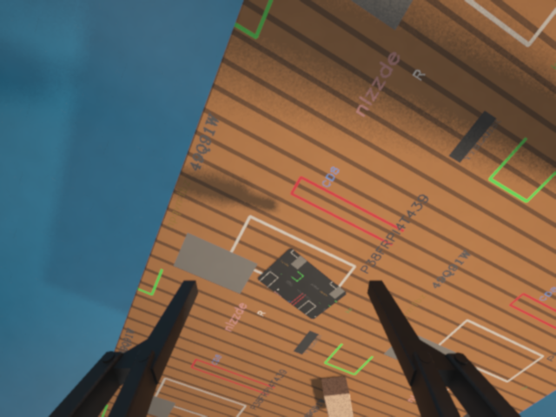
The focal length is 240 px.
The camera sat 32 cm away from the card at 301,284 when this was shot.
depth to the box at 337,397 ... 36.7 cm
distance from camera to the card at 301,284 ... 32 cm
